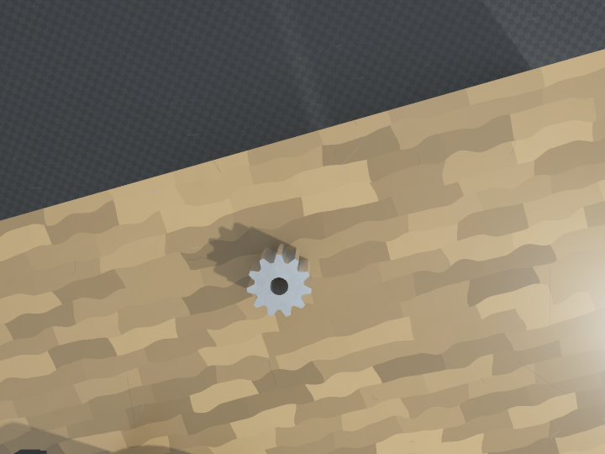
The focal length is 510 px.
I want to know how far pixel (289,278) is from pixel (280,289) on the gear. About 11 mm
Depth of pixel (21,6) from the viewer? About 977 mm
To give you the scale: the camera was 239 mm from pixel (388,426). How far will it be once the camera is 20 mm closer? 219 mm
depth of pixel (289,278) About 206 mm
